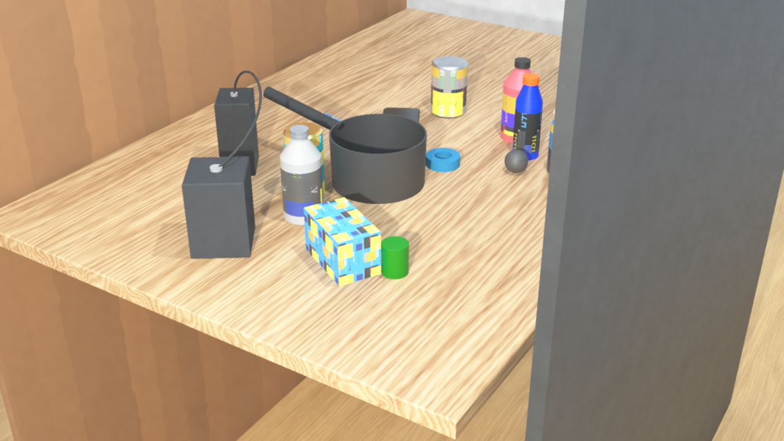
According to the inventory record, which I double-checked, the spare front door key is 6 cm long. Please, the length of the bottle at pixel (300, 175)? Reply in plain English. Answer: 17 cm.
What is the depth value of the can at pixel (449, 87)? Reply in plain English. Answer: I'd say 190 cm.
